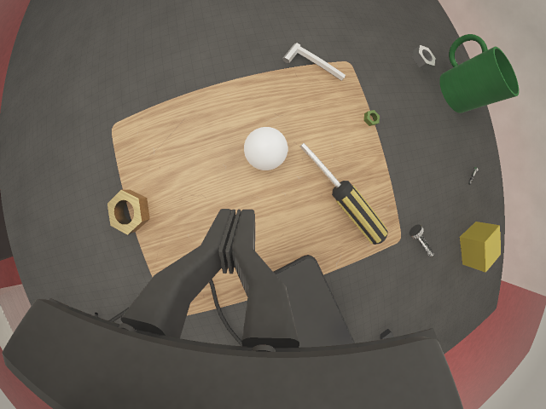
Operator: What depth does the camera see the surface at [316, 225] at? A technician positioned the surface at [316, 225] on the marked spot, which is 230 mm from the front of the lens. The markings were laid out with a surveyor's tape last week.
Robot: 230 mm.
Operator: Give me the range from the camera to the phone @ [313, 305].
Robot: 227 mm.
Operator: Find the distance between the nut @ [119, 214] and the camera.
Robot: 195 mm.
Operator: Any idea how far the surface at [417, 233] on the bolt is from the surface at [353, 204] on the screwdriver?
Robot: 102 mm.
